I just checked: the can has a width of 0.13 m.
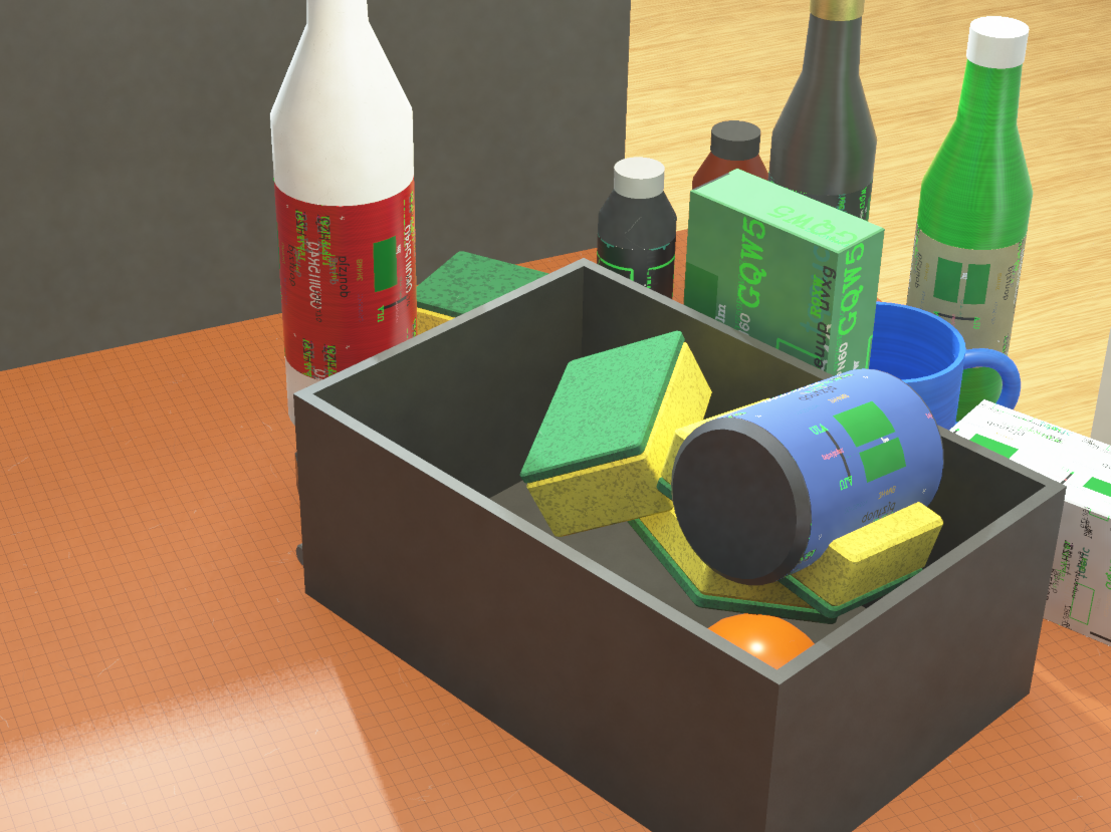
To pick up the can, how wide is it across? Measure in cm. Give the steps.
Actual span = 13.0 cm (from the question)
There's nothing to calculate: the width is 13.0 cm.
